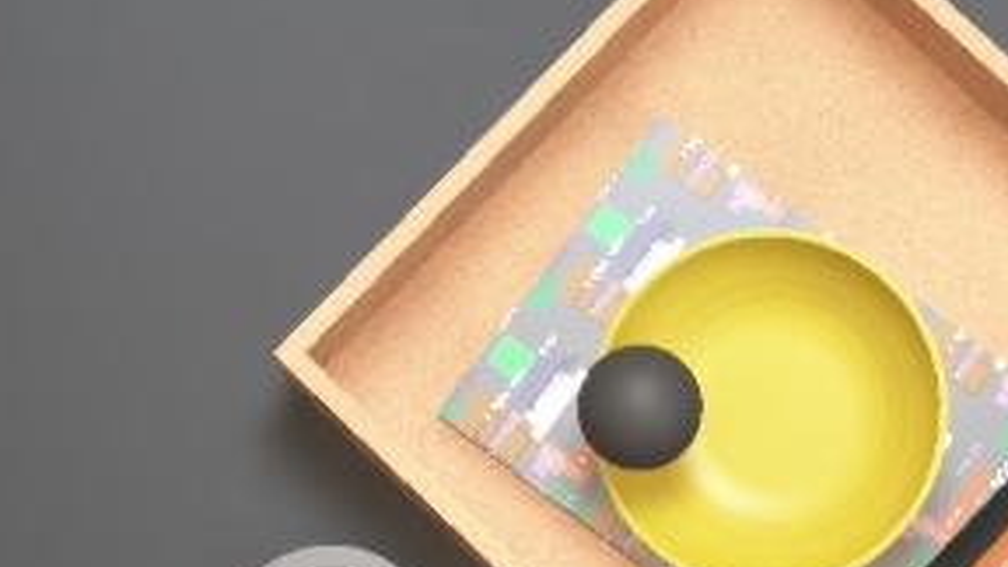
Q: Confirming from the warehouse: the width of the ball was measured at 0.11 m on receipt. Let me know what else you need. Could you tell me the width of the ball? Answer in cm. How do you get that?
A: True span ~ 11.0 cm (from the question)
So the width is 11.0 cm.
